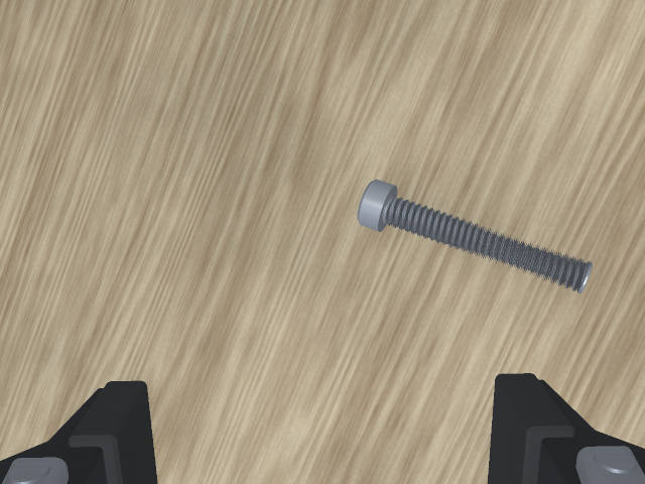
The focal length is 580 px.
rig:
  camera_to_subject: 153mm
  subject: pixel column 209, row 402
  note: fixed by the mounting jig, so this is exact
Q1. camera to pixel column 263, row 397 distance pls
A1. 148mm

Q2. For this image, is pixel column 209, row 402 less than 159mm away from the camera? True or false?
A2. true

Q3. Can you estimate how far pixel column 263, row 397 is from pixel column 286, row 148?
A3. 64mm

